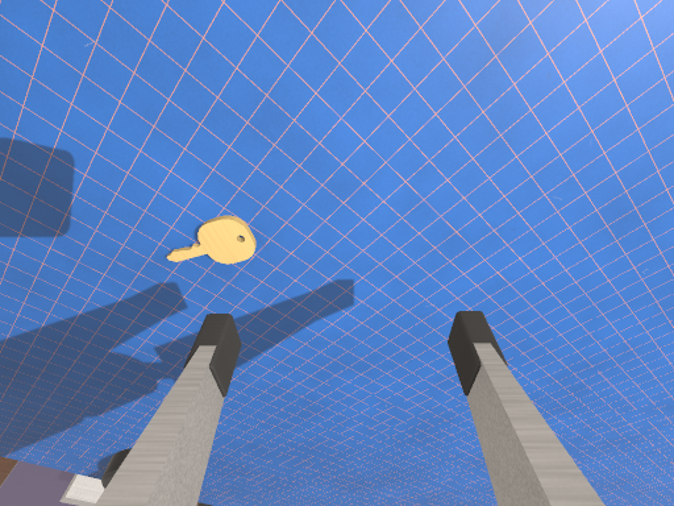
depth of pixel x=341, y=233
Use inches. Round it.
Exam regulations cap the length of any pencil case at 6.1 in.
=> Around 6 in
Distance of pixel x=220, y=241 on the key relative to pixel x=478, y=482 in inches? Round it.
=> Around 16 in
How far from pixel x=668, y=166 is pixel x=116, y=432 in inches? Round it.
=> Around 16 in
